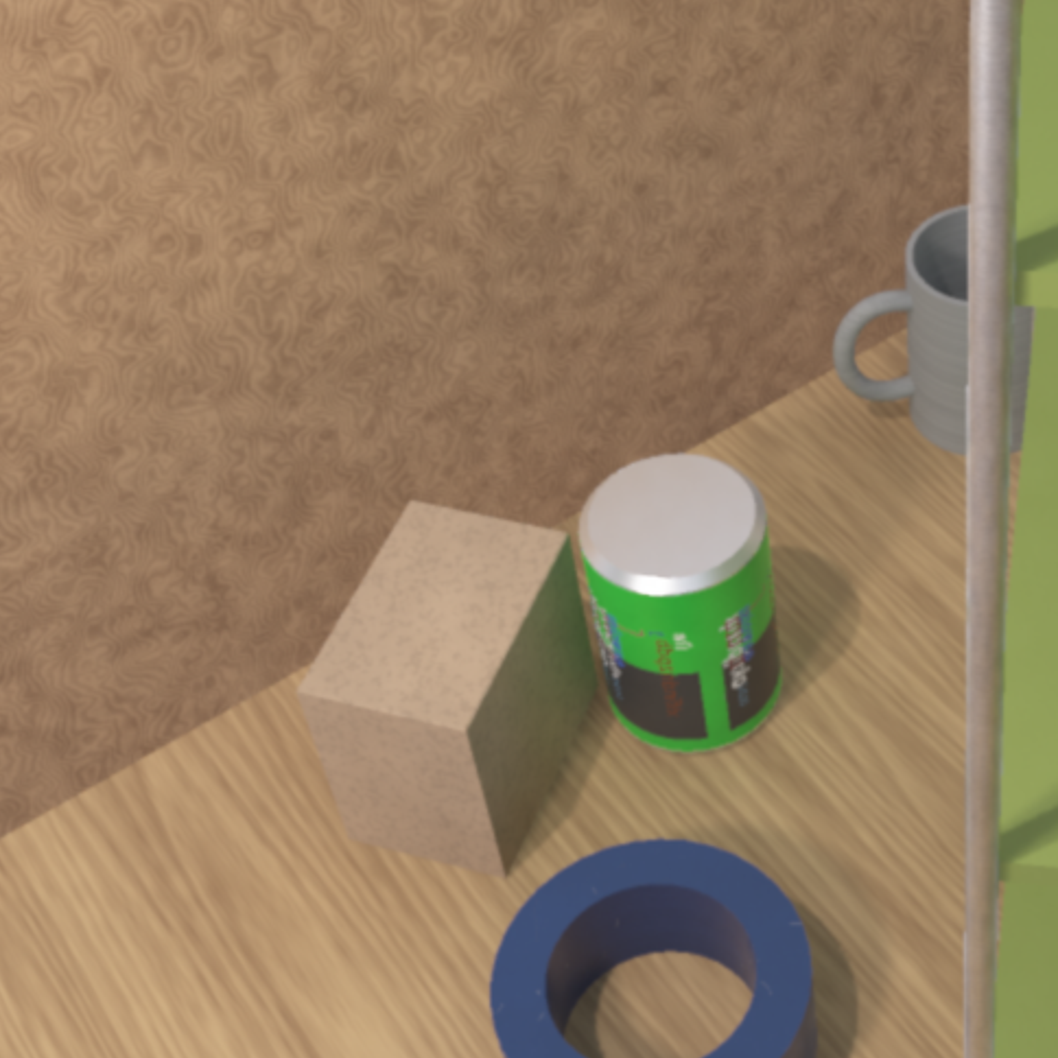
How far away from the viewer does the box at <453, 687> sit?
Roughly 794 millimetres.

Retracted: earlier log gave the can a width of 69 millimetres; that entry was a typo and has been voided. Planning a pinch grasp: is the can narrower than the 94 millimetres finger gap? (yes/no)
Yes.

